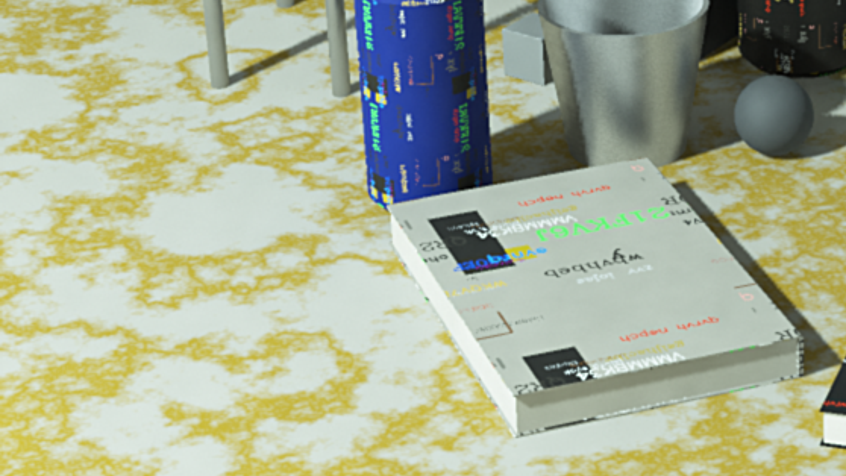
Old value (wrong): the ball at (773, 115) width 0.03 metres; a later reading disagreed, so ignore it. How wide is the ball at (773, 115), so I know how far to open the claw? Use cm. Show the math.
Distance from the camera ≈ 162.2 cm
Endpoints: (746, 142), (800, 88)
Size in pixels = √((800 - 746)² + (142 - 88)²) = 76 px
Focal length ≈ 3060 px
Real size = distance from the camera · size in pixels / focal length = 162.2 · 76 / 3060 = 4.0 cm
